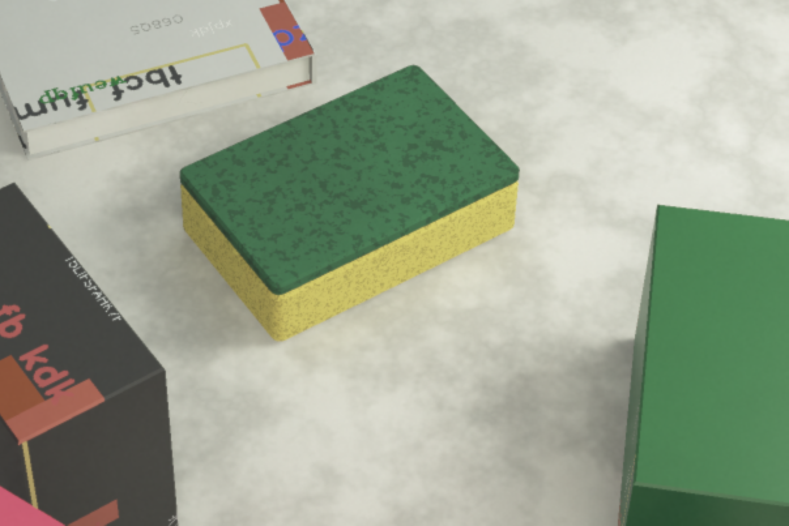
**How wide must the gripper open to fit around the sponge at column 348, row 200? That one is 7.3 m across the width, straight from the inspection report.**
7.3 m can't be right. It looks like about 7.3 cm.

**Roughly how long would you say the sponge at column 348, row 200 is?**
About 11.1 cm.

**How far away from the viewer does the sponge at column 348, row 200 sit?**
About 76.7 cm.

